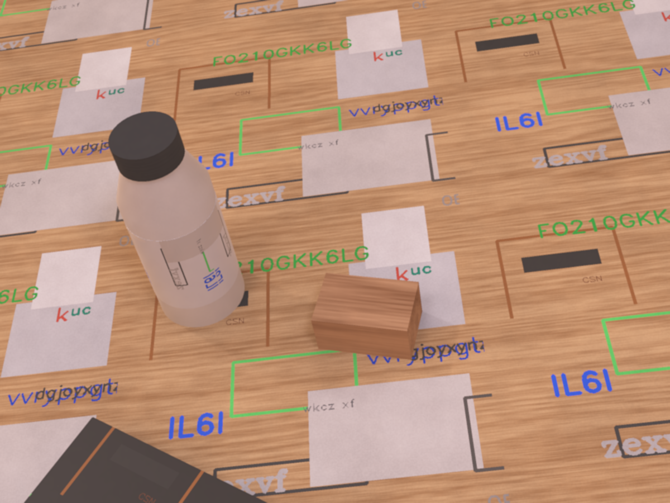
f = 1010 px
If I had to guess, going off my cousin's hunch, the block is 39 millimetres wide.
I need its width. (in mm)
Around 49 millimetres.
